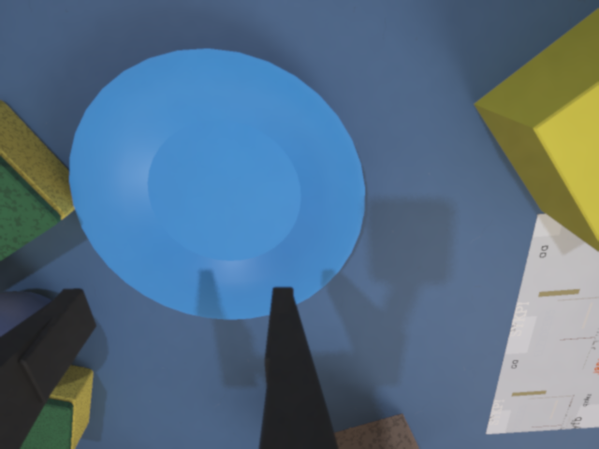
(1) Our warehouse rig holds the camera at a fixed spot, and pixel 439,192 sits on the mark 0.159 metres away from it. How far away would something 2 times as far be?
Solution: 0.318 metres
